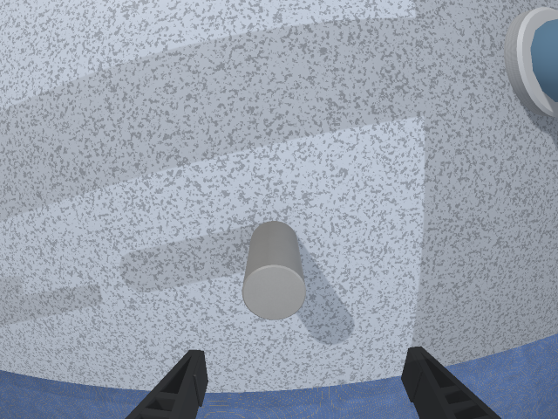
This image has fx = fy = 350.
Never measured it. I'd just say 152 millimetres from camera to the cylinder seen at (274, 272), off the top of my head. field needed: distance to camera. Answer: The range from the camera to the cylinder seen at (274, 272) is 177 millimetres.
